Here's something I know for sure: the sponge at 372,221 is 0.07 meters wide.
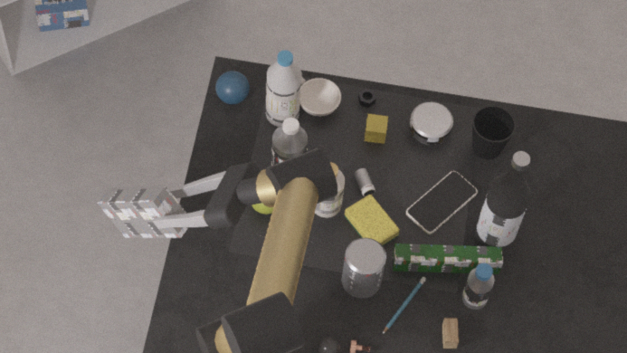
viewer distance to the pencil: 2.52 meters
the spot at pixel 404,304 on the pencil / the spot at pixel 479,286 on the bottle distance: 0.16 meters
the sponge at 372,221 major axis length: 0.1 meters
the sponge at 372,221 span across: 0.07 meters
